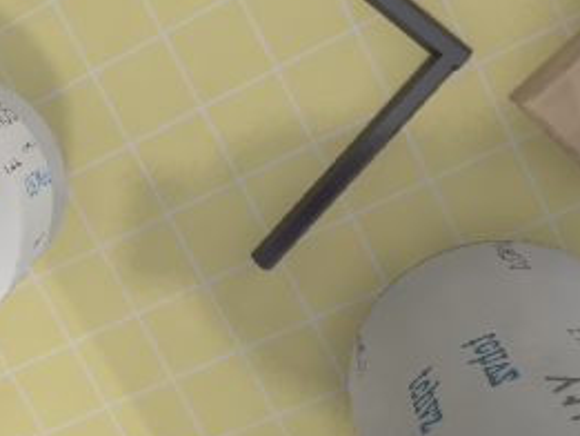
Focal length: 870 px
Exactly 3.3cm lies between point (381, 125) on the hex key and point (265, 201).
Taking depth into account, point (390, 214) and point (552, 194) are 3.6cm apart.
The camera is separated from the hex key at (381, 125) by 20.6cm.
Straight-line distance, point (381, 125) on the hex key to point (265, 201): 3.3cm.
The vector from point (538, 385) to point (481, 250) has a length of 6.7cm.
